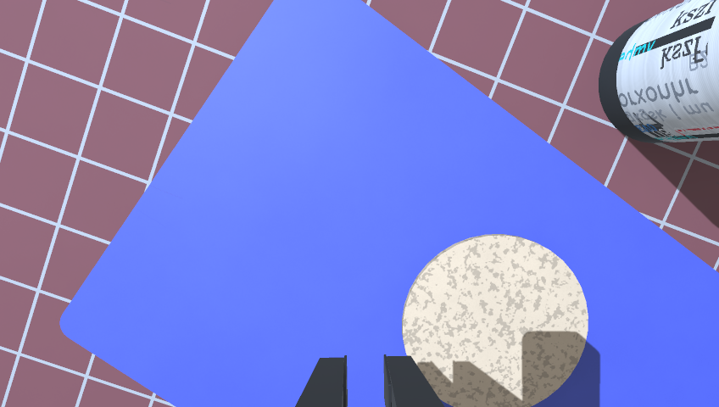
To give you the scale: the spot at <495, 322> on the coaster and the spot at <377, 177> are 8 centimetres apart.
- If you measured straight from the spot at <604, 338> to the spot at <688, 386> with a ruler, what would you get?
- 4.5 centimetres
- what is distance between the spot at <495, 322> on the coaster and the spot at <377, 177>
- 8 centimetres
